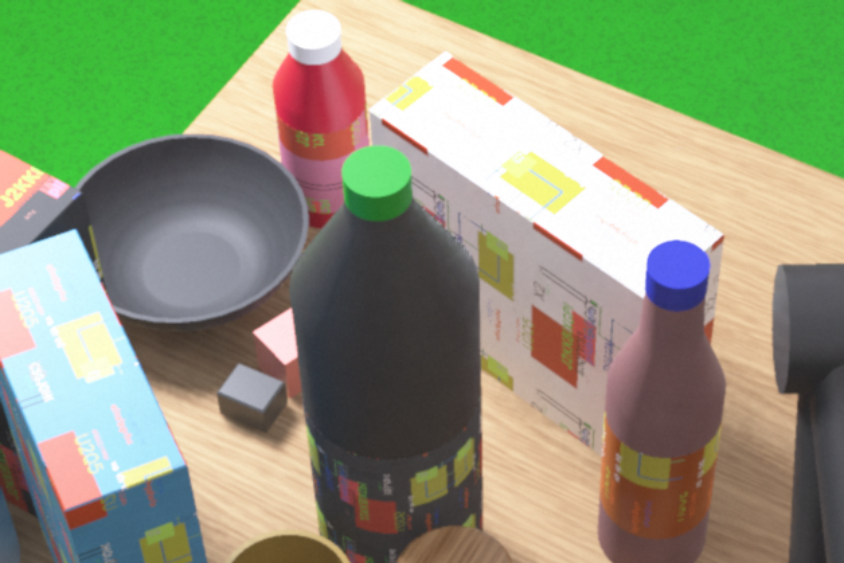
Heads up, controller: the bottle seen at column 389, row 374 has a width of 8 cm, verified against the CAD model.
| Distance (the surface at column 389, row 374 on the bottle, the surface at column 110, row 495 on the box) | 13 cm. |
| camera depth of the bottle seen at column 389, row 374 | 94 cm. |
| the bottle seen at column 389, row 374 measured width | 8 cm. |
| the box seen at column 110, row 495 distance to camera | 90 cm. |
